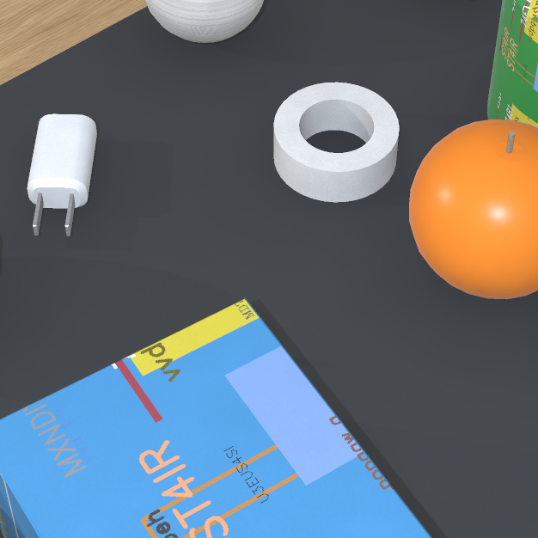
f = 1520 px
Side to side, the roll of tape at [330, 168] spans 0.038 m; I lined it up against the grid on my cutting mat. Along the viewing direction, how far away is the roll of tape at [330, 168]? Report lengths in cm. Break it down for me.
Actual span ≈ 3.8 cm, as given
Edges: (273, 142), (397, 142)
Span in pixels = 397 − 273 = 124 px
Depth = focal length × actual span / span in pixels = 1520 × 3.8 / 124 = 46.6 cm
